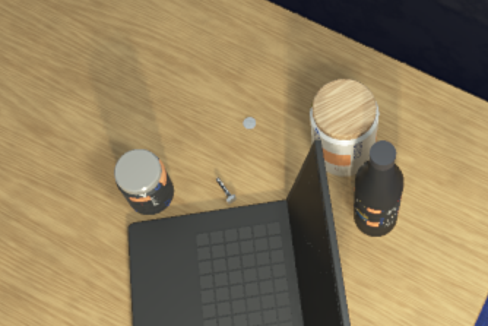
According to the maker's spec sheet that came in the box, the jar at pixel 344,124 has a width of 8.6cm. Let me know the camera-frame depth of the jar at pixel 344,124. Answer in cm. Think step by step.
True size ≈ 8.6 cm (your figure)
Edge pixels: (311, 127), (376, 127)
Apparent size = 376 − 311 = 65 px
Focal length ≈ 860 px
Distance from the camera = focal length × true size / apparent size = 860 × 8.6 / 65 = 113.8 cm
